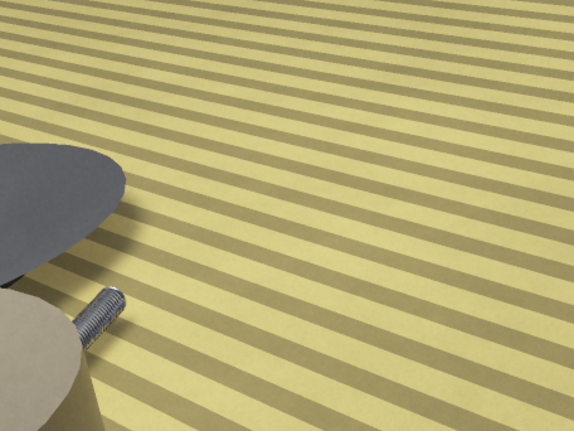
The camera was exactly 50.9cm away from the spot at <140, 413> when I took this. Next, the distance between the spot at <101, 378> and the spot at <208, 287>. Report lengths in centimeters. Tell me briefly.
I get 6.9cm.

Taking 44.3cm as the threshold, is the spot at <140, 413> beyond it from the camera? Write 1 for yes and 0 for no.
1

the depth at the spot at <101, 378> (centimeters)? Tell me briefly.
53.9cm from the camera.

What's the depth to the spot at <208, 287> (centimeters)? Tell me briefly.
The depth is 59.3cm.

